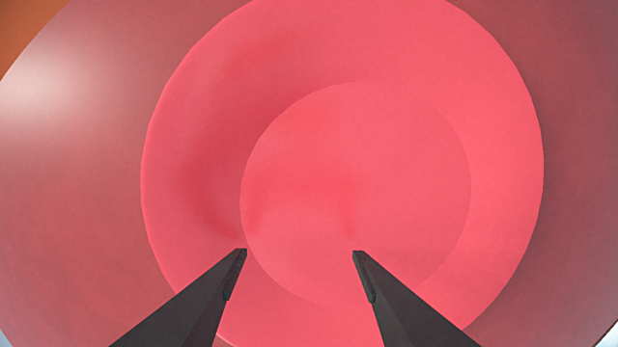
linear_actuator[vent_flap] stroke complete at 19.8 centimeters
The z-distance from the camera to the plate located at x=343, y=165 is 11.9 centimeters.
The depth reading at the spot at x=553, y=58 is 11.1 centimeters.
